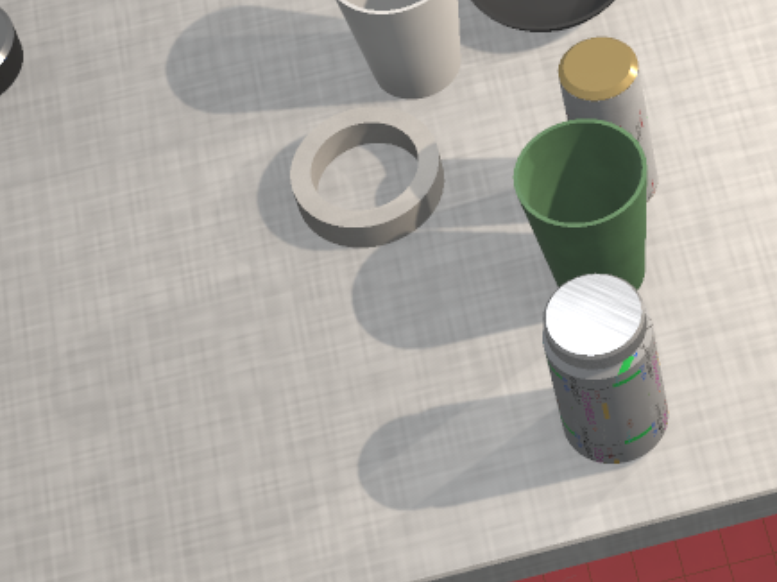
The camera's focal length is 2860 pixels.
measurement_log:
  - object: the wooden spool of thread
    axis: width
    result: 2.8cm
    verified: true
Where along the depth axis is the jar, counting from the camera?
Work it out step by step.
Actual size ≈ 6.7 cm
Edge pixels: (551, 381), (658, 356)
Size in pixels = √((658 - 551)² + (381 - 356)²) = 110 px
Depth = focal length · actual size / size in pixels = 2860 · 6.7 / 110 = 174.2 cm
